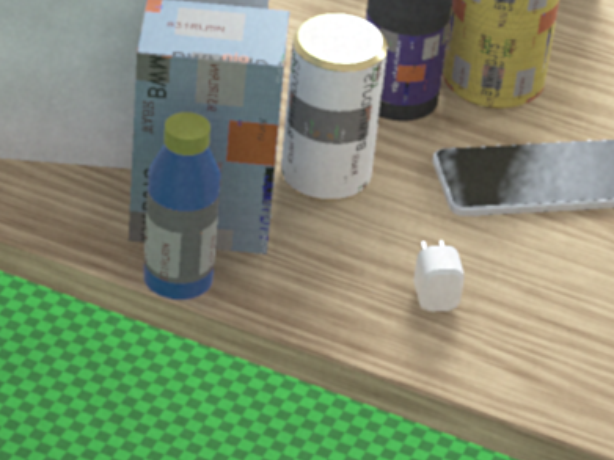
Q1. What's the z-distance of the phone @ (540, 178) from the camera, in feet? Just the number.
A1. 6

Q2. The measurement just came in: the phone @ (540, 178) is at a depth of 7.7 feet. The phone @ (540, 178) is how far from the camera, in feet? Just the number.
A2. 7.7

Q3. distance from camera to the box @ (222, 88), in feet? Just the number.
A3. 7

